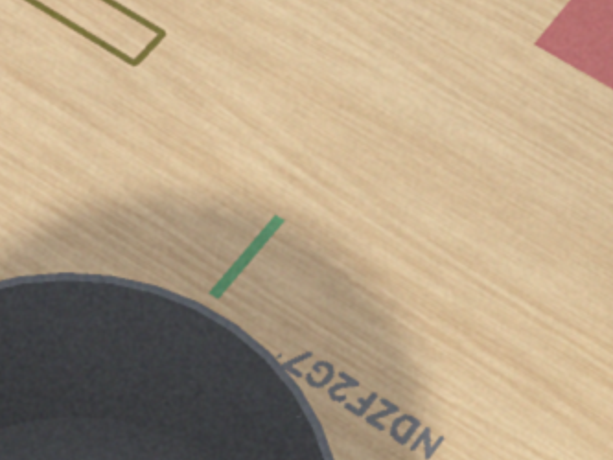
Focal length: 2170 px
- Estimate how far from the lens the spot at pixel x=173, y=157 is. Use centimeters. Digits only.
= 83.5
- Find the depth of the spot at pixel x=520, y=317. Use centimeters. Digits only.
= 80.7
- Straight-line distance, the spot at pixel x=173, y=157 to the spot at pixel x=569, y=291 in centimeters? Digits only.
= 15.9
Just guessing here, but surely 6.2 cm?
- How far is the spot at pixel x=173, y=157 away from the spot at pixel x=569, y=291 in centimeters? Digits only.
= 15.9
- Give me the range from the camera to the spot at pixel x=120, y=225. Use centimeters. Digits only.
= 81.7
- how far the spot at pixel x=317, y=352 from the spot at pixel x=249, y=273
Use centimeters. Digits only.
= 4.2
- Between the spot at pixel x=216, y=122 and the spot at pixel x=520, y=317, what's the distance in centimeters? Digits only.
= 14.1
